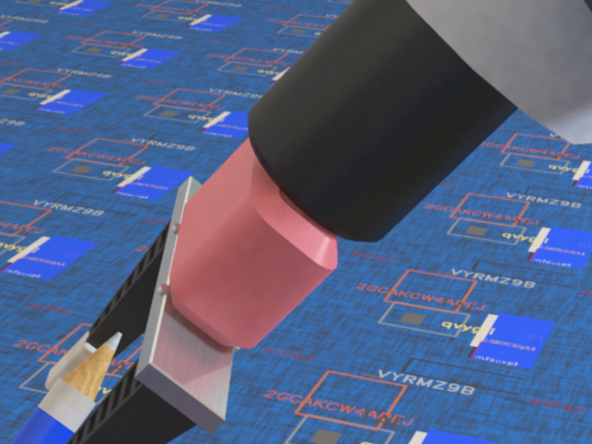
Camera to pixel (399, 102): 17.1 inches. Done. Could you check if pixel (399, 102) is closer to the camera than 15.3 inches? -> no
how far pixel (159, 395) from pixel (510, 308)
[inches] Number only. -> 53.9
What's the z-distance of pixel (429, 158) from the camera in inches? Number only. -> 17.5
